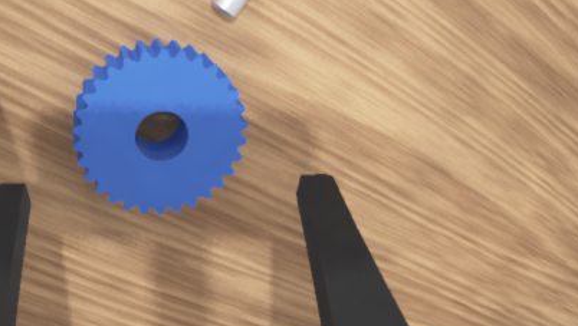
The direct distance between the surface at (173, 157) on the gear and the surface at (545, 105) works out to 12.4 cm.
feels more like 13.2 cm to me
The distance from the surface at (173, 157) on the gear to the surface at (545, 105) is 12.4 cm.
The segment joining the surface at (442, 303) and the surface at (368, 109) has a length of 8.4 cm.
